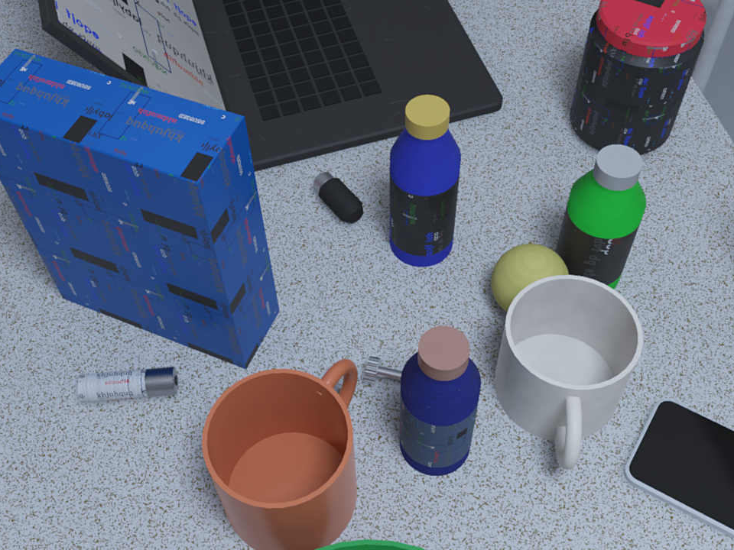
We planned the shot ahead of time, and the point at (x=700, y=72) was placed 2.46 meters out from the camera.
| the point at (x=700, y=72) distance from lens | 2.46 meters |
